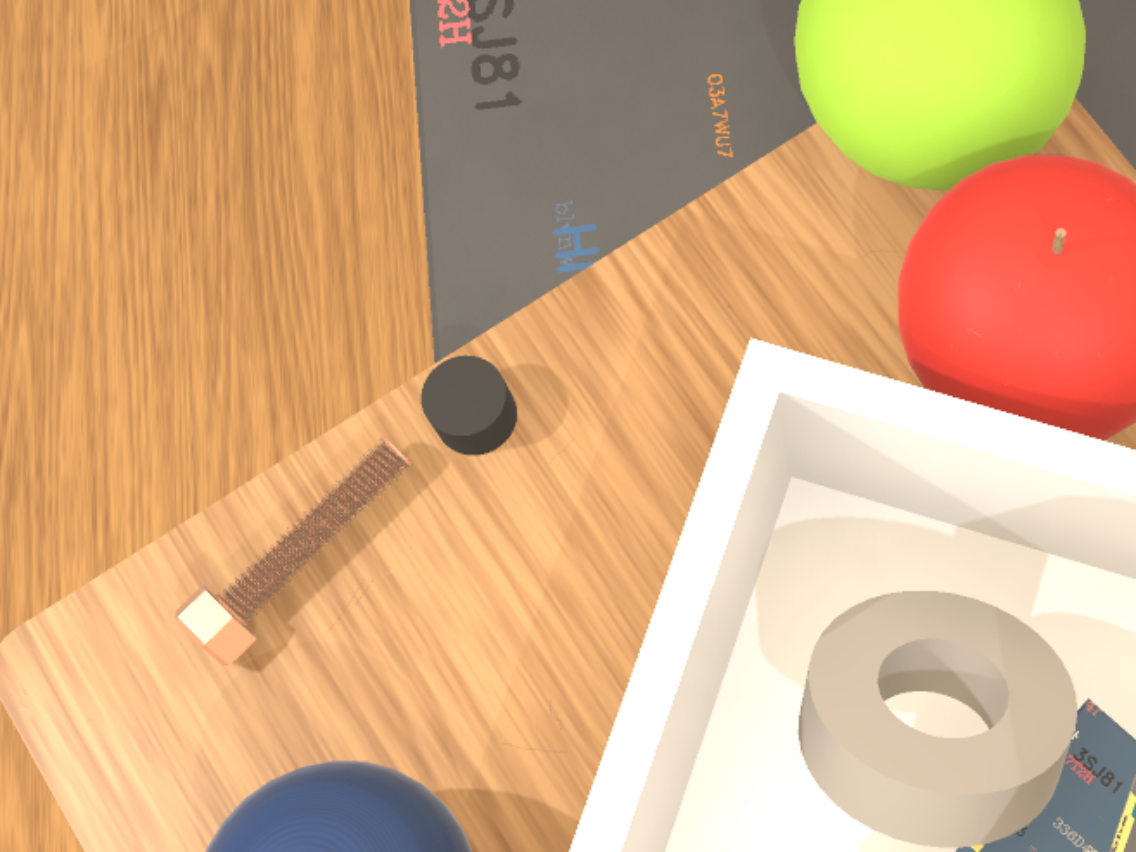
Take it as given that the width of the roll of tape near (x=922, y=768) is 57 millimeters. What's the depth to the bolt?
473 millimeters.
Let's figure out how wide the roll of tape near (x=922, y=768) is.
57 millimeters.
